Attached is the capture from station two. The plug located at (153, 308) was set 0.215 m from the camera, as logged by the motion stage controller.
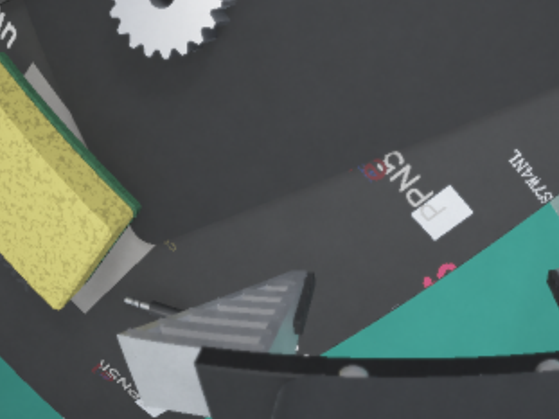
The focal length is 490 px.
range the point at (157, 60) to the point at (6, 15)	0.083 m
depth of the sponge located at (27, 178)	0.174 m
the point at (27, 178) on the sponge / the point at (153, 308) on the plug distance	0.078 m
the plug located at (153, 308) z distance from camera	0.215 m
